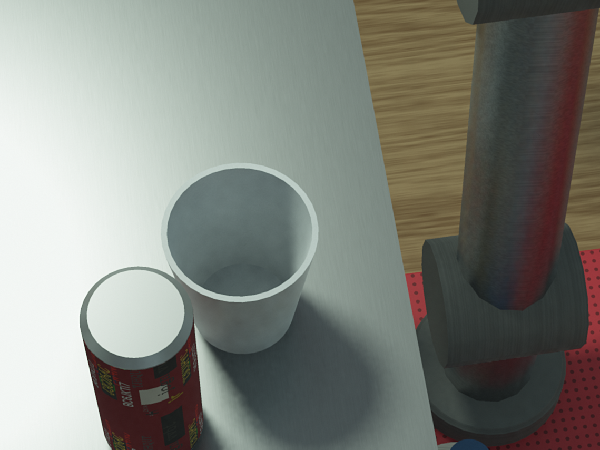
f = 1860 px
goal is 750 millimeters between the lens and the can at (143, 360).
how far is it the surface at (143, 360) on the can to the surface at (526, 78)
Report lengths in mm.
about 455 millimeters
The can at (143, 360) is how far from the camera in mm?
about 852 millimeters
